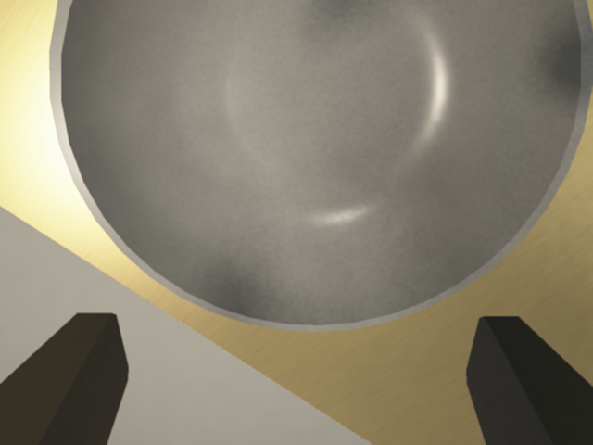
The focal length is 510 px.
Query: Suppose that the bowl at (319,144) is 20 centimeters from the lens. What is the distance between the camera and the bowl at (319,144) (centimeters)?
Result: 20 centimeters
